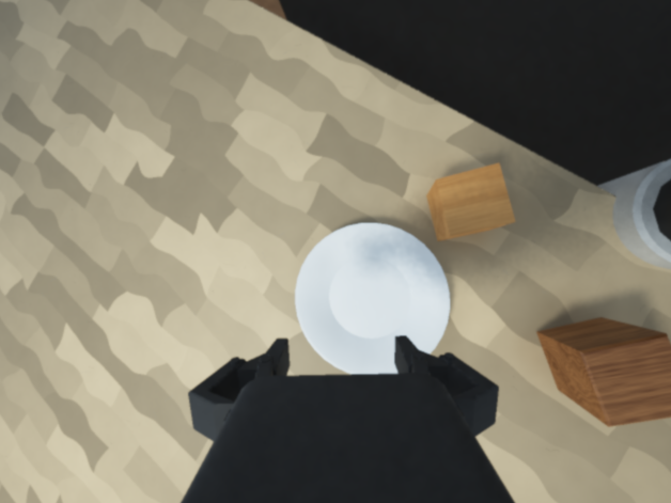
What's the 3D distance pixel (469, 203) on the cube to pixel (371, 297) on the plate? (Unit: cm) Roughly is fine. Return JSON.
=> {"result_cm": 12}
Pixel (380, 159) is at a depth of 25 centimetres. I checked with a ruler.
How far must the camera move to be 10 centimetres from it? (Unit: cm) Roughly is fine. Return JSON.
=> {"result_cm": 15}
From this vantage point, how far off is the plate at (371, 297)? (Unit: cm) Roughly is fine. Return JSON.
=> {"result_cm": 24}
